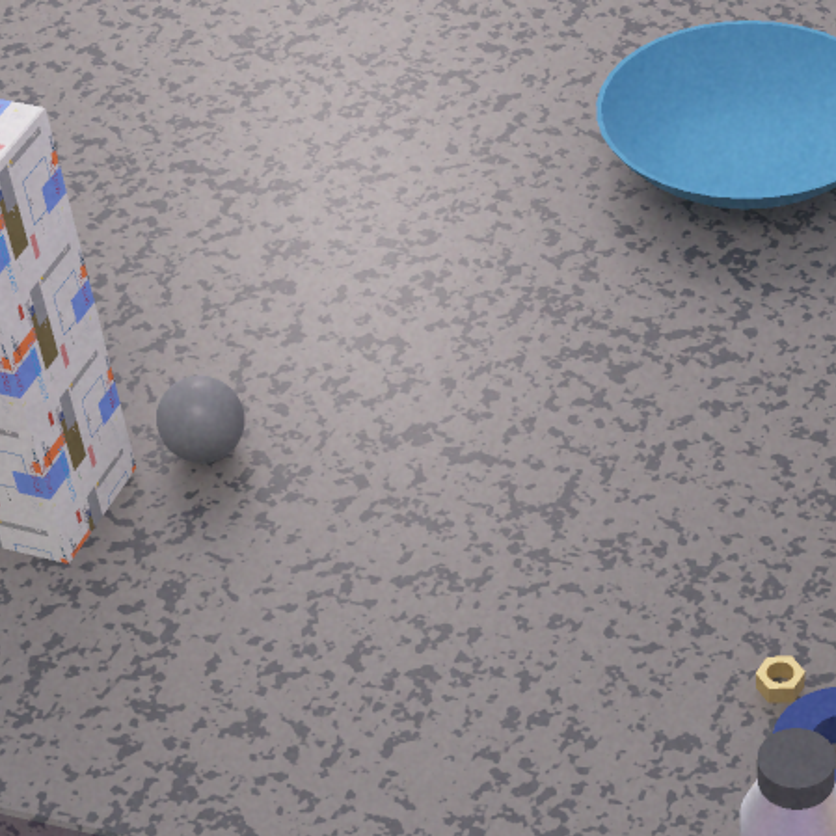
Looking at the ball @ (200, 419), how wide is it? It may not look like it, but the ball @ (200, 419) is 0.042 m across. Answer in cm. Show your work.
Real size: about 4.2 cm (your figure)
So the width is 4.2 cm.
